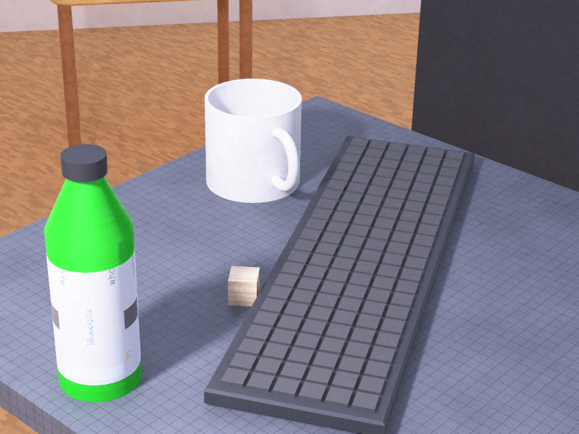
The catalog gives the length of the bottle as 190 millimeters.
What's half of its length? 95 millimeters
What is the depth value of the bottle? 809 millimeters
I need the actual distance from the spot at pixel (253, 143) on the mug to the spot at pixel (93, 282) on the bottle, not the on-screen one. 319 millimeters
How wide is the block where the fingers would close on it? 25 millimeters
